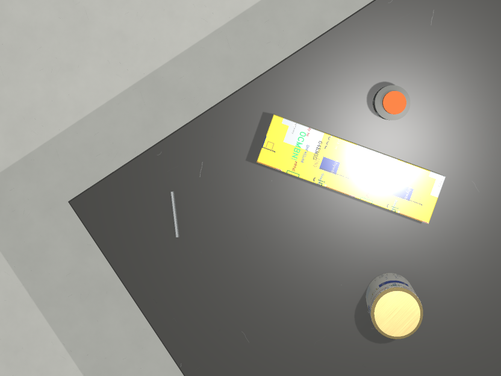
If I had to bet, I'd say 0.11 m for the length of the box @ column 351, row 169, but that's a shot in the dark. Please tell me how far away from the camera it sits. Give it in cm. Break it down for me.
True size ≈ 23.9 cm
Endpoints: (265, 137), (436, 199)
Size in pixels = sqrt((436 - 265)^2 + (199 - 137)^2) = 182 px
Focal length ≈ 1040 px
Distance from the camera = focal length * true size / size in pixels = 1040 * 23.9 / 182 = 136.6 cm
